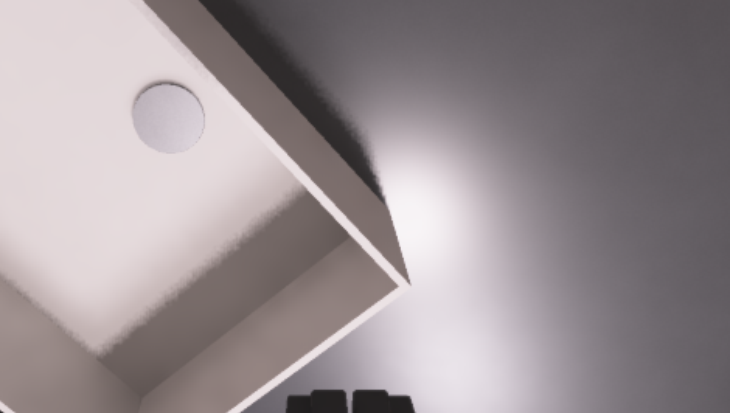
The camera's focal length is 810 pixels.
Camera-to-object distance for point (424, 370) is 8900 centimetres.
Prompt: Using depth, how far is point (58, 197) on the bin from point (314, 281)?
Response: approximately 9.5 centimetres

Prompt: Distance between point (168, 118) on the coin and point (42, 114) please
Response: approximately 4.2 centimetres

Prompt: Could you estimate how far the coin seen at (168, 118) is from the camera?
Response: approximately 26.4 centimetres

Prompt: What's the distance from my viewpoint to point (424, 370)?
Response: Roughly 32 centimetres. The 8900 centimetres figure must have the wrong number or unit.

